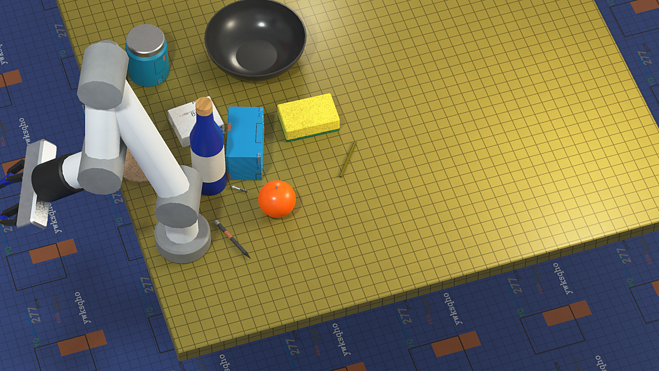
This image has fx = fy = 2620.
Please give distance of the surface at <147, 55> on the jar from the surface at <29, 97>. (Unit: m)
Approximately 1.16 m.
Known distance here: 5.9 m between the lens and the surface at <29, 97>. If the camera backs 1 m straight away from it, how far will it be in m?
6.9 m.
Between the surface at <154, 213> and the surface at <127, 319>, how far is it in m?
Approximately 1.04 m.
